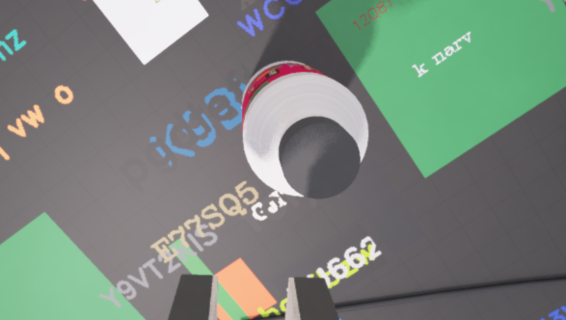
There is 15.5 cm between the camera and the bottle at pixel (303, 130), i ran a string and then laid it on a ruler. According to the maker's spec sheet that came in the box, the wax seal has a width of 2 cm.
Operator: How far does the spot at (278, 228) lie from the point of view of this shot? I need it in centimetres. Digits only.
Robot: 29.6
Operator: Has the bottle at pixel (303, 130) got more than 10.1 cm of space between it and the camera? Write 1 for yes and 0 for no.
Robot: 1
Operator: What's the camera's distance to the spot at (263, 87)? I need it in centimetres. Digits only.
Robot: 19.5
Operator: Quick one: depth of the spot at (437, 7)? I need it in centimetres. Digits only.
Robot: 26.1
